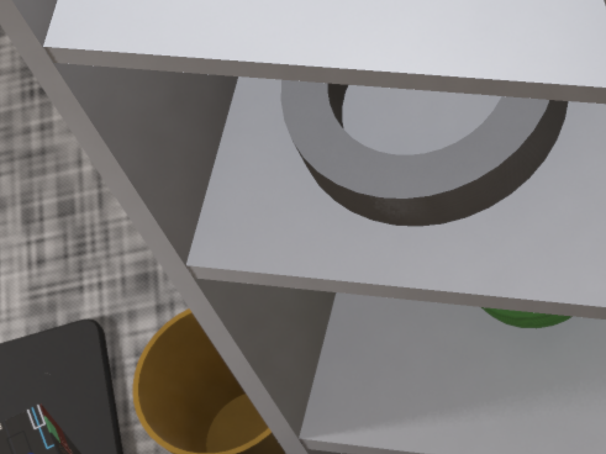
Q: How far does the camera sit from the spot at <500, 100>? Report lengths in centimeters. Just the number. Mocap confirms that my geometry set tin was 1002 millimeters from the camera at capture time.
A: 123.6
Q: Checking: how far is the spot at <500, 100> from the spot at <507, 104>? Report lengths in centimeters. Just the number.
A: 0.4
